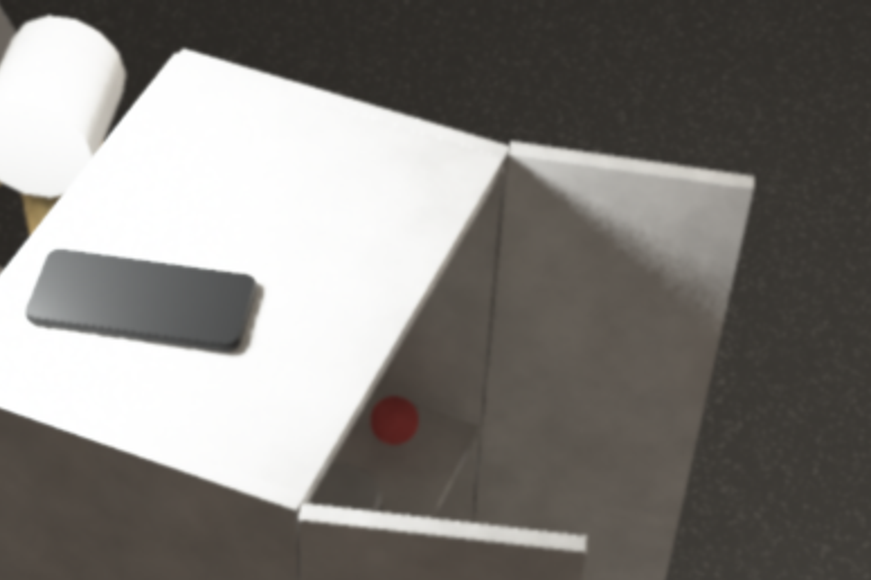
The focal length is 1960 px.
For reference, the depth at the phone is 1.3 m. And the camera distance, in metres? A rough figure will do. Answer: 1.3 m.
